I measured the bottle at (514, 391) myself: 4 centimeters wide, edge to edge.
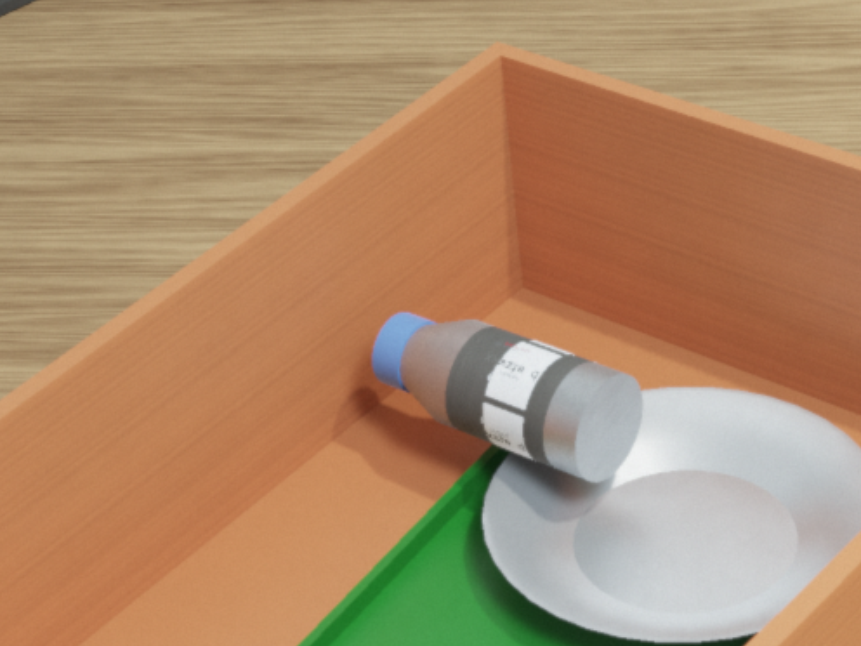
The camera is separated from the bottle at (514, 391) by 108 centimeters.
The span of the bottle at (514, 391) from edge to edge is 4 centimeters.
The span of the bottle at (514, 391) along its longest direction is 11 centimeters.
